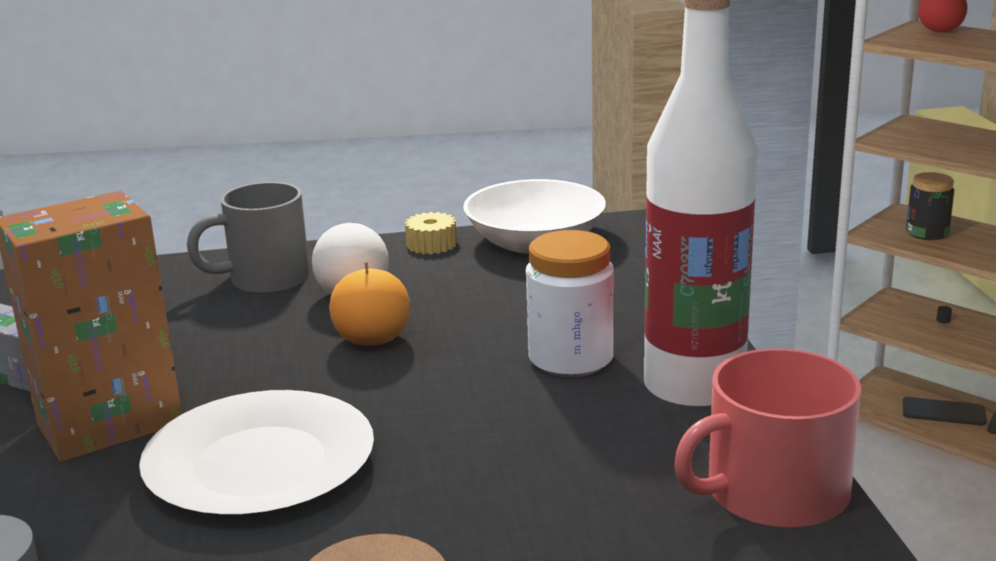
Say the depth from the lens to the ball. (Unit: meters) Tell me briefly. Its depth is about 1.075 m.
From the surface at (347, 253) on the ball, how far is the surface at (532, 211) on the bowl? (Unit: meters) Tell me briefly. Close to 0.249 m.
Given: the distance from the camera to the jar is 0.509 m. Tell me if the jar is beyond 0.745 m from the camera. No.
